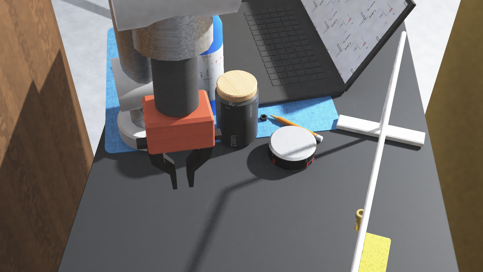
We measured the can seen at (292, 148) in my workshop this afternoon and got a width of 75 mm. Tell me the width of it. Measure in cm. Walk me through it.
True span = 7.5 cm (given)
No estimate is needed, so the answer is 7.5 cm.
